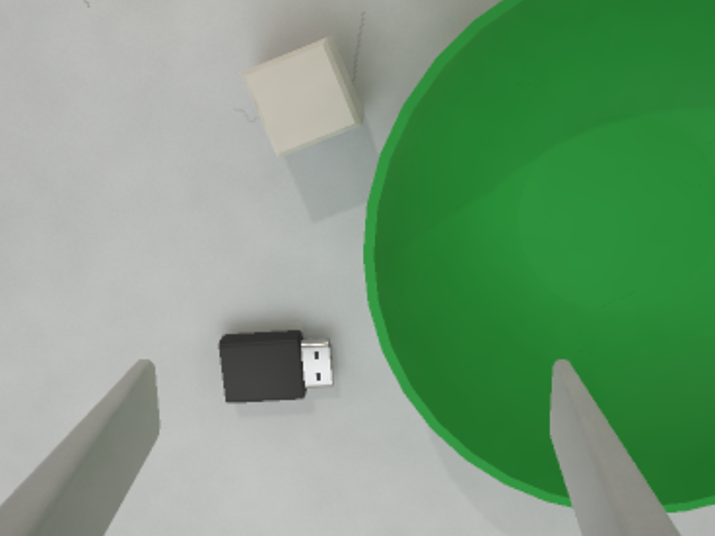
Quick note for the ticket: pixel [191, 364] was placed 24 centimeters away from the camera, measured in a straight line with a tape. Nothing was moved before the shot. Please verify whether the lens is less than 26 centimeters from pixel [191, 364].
Yep

